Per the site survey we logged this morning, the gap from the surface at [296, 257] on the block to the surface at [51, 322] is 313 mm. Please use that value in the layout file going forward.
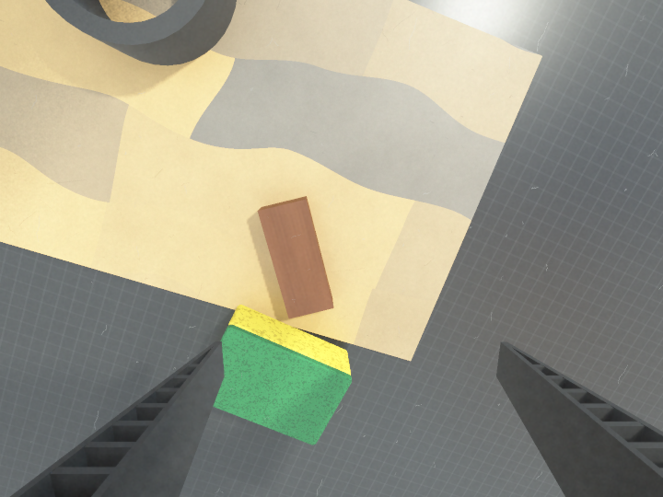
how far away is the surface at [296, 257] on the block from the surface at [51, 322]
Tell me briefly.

That's given as 313 mm.

